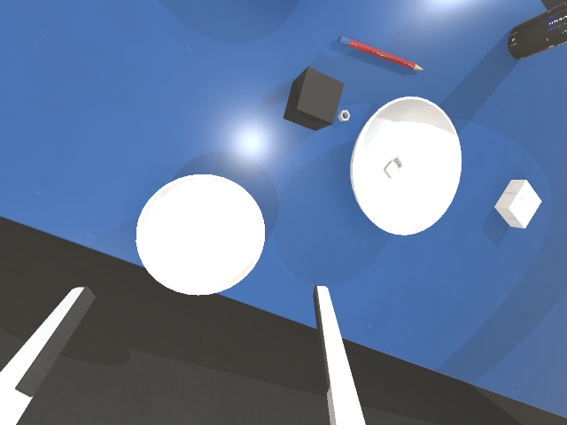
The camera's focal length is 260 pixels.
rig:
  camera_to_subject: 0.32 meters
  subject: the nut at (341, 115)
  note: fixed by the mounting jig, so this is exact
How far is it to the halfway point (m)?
That would be 0.16 meters.
